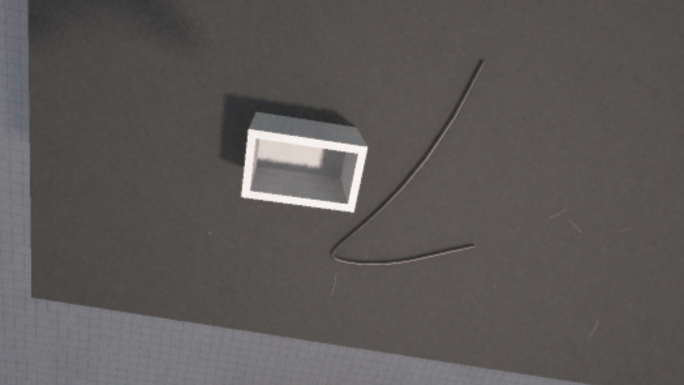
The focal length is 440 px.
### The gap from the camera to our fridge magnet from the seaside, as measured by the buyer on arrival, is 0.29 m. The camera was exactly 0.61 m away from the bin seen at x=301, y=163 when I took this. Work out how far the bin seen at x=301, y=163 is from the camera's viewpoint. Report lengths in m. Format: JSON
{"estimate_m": 0.61}

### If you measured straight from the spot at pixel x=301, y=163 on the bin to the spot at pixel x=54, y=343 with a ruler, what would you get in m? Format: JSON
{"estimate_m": 1.93}

